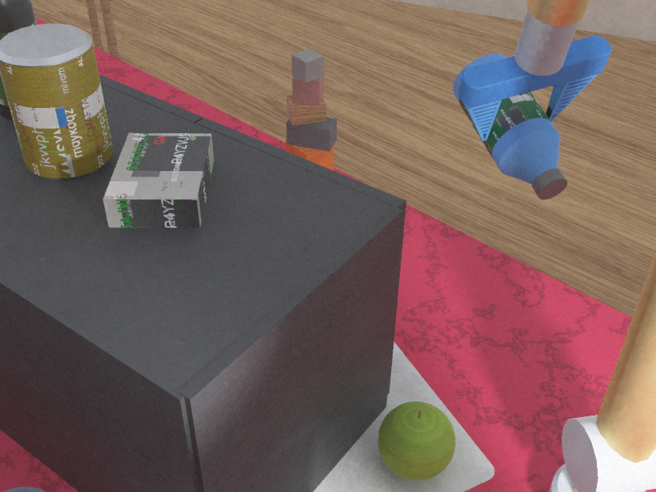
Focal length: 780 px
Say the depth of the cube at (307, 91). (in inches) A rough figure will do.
About 40 inches from the camera.
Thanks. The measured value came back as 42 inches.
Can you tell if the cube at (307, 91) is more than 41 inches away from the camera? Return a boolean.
True
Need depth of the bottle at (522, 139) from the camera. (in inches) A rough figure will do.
The depth is 30 inches.
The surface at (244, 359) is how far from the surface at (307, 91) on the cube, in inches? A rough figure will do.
24 inches
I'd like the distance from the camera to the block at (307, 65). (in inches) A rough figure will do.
The camera is 41 inches from the block at (307, 65).
